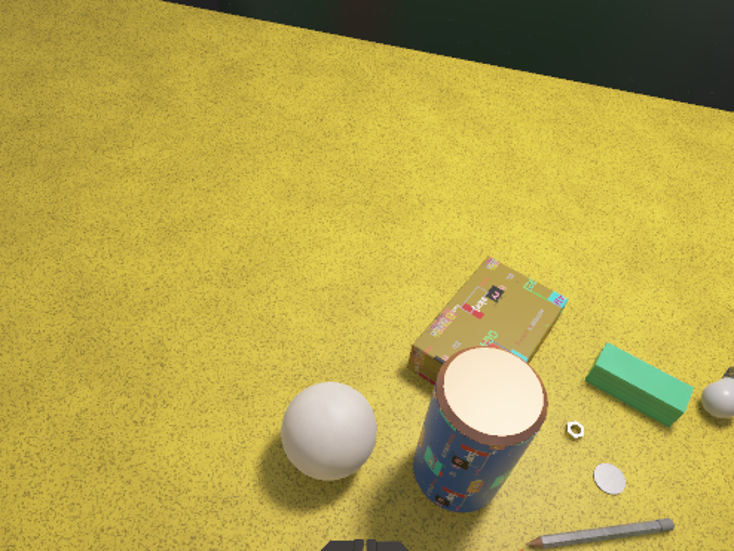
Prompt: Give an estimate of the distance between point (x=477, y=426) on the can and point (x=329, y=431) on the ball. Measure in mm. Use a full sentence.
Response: The distance from point (x=477, y=426) on the can to point (x=329, y=431) on the ball is 104 mm.

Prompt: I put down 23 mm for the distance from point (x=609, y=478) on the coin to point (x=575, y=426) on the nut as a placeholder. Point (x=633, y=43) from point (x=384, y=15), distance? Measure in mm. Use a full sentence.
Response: Point (x=633, y=43) and point (x=384, y=15) are 1133 mm apart.

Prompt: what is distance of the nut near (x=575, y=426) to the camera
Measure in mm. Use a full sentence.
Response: Along the camera's viewing axis, the nut near (x=575, y=426) is 436 mm out.

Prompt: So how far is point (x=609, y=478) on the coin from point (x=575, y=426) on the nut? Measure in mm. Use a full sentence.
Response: Taking depth into account, point (x=609, y=478) on the coin and point (x=575, y=426) on the nut are 45 mm apart.

